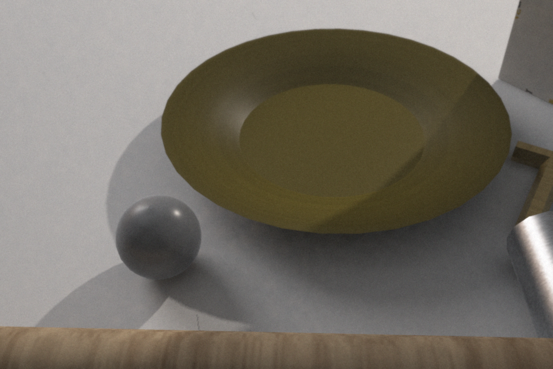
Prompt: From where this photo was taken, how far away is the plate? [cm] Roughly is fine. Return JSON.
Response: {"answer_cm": 26}

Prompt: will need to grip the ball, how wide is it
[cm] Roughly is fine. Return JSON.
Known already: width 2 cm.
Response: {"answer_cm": 2}

